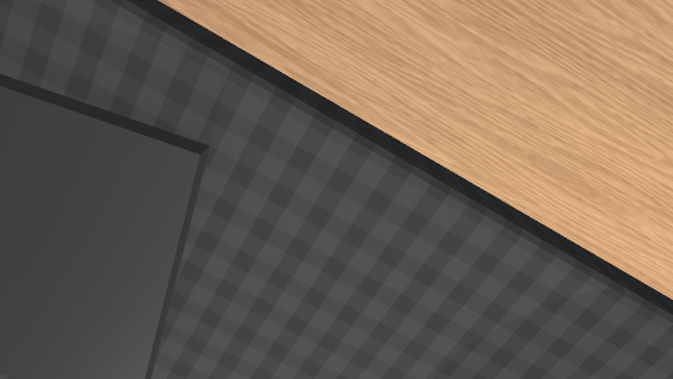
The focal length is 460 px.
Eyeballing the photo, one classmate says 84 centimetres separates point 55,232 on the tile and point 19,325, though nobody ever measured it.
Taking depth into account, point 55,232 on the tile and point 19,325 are 4.2 centimetres apart.
